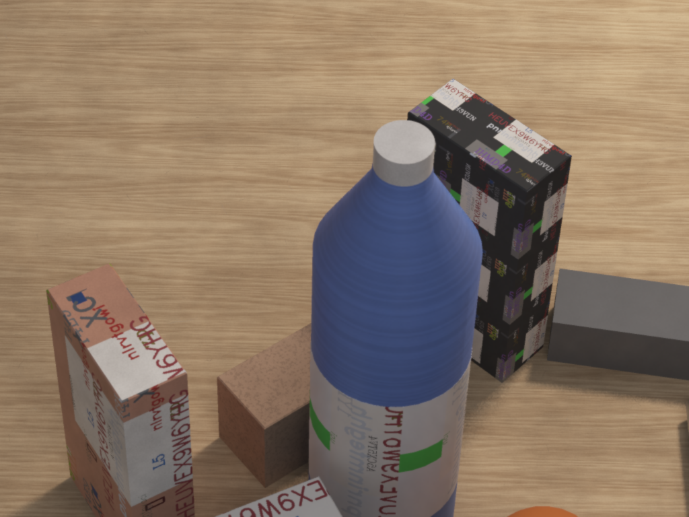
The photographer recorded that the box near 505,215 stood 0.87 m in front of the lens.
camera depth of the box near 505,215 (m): 0.87
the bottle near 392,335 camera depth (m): 0.764
